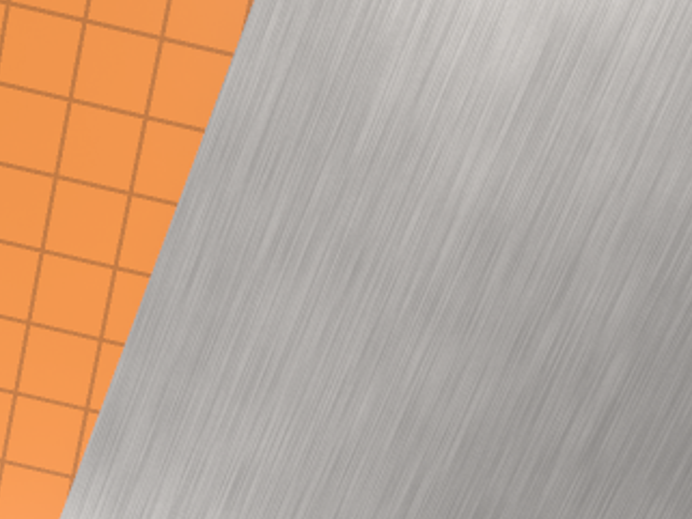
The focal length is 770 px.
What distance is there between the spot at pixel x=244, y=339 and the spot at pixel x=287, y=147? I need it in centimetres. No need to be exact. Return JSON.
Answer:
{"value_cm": 4}
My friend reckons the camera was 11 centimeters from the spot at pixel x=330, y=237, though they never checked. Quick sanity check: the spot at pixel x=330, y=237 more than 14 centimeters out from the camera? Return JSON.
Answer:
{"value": true}
